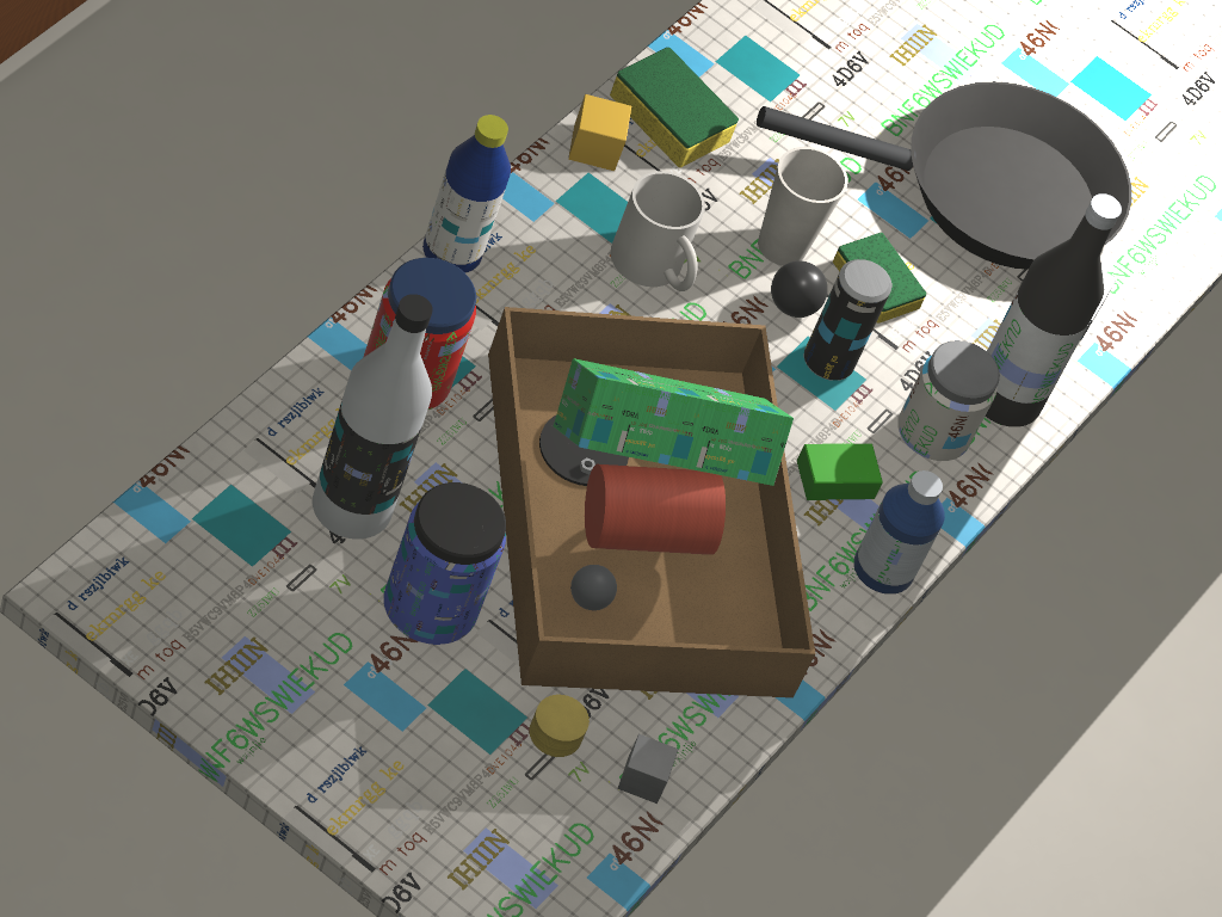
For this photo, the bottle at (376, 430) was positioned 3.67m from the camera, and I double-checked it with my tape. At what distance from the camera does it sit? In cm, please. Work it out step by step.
Depth ≈ 367.0 cm (as stated)
There's nothing to calculate: the depth is 367.0 cm.
